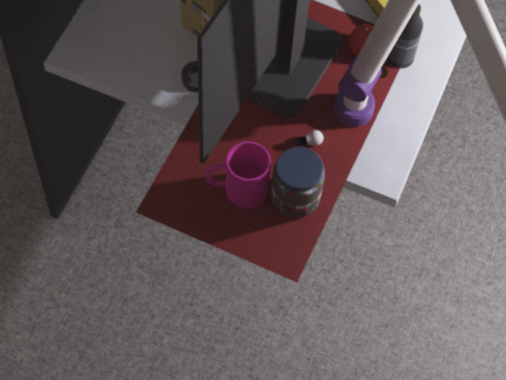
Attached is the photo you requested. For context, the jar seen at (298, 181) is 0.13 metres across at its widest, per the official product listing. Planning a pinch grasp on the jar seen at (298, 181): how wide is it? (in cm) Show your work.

Physical size = 13.0 cm (as stated)
There's nothing to calculate: the width is 13.0 cm.
